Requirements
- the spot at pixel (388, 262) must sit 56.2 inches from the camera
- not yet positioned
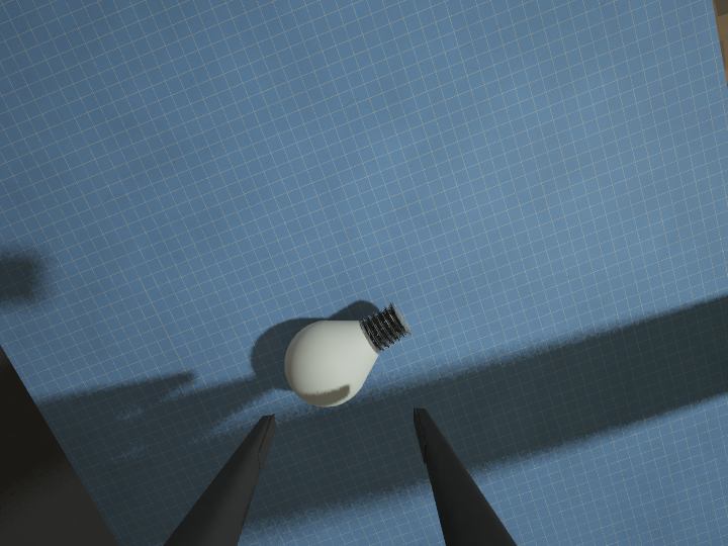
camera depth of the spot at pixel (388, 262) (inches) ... 9.8
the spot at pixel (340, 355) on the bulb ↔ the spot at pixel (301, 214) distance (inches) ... 4
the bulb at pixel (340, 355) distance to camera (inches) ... 8.2
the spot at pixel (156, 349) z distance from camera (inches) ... 10.1
